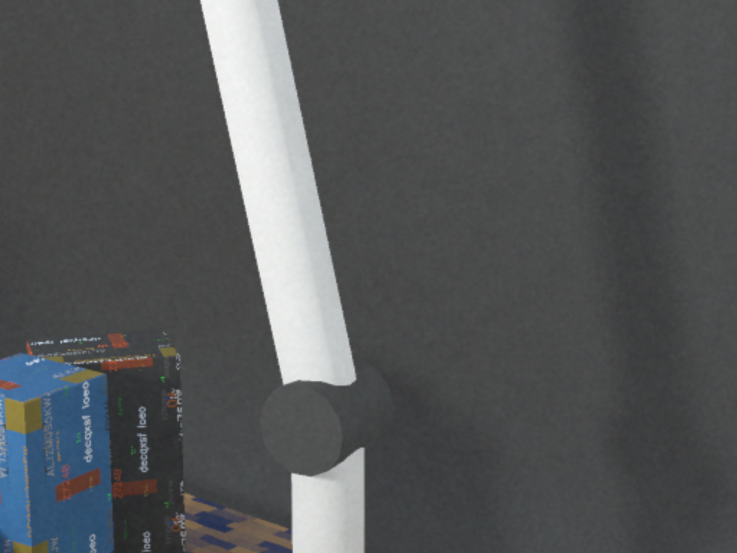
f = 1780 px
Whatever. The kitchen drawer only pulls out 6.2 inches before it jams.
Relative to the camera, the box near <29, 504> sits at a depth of 41.3 inches.
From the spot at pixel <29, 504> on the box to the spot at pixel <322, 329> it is 7.9 inches.
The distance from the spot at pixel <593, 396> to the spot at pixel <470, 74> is 9.6 inches.
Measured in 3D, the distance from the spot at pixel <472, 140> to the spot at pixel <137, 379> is 11.8 inches.
